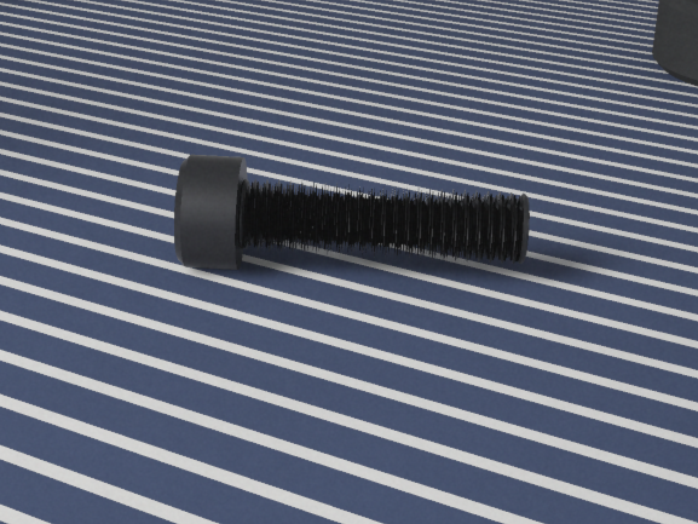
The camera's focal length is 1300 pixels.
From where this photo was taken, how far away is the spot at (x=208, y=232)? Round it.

34 cm

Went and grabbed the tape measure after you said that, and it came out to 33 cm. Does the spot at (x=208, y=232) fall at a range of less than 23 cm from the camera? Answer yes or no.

No

